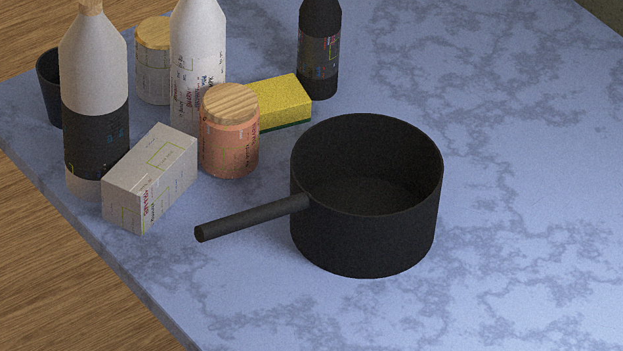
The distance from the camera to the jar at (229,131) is 8.8 ft.
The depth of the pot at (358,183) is 9 ft.
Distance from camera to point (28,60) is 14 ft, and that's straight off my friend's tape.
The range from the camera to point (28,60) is 14 ft.
